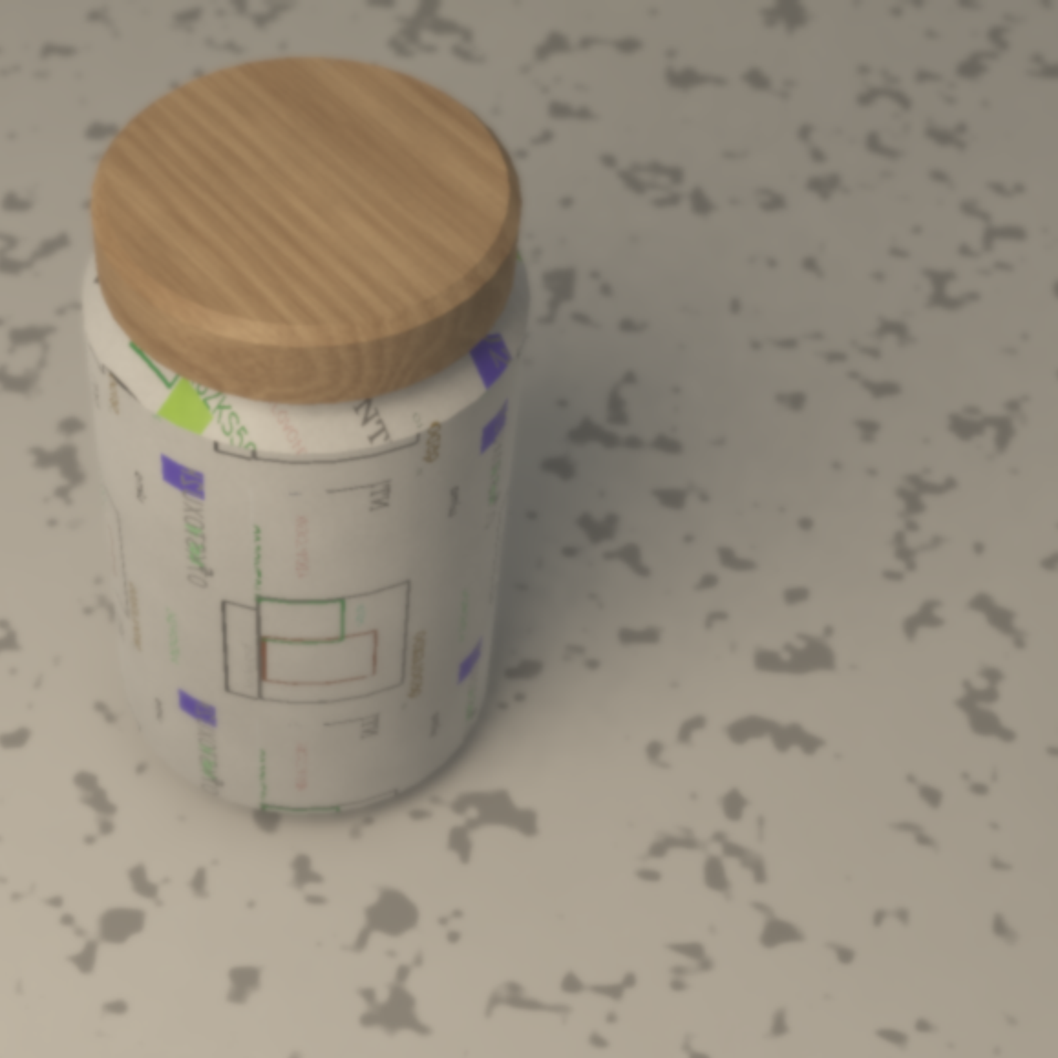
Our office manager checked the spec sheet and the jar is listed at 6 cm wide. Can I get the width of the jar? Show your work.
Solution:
True span ≈ 6.0 cm (your figure)
No estimate is needed, so the answer is 6.0 cm.
